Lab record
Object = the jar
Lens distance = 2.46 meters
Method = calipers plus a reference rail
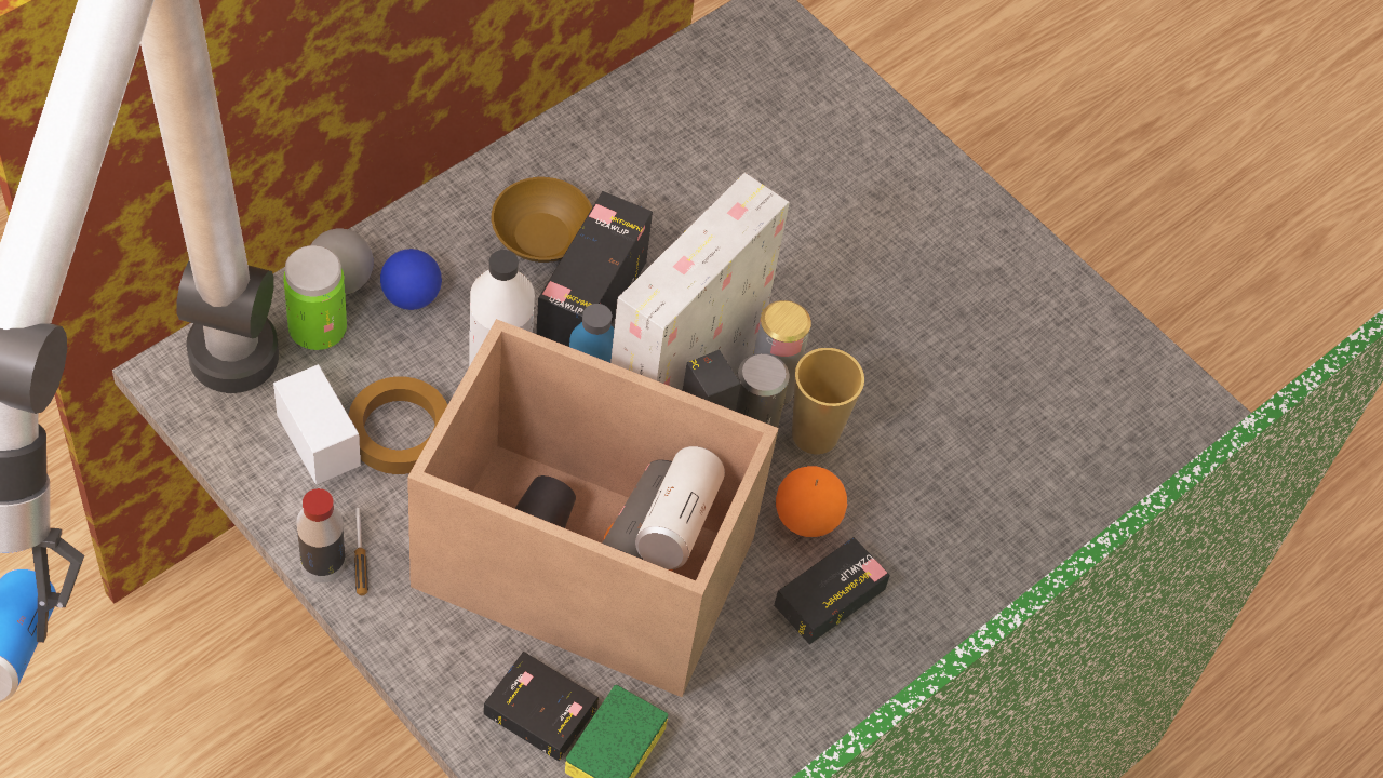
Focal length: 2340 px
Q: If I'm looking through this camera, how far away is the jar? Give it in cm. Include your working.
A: Distance from the camera ~ 246.0 cm (your figure)
No estimate is needed, so the answer is 246.0 cm.
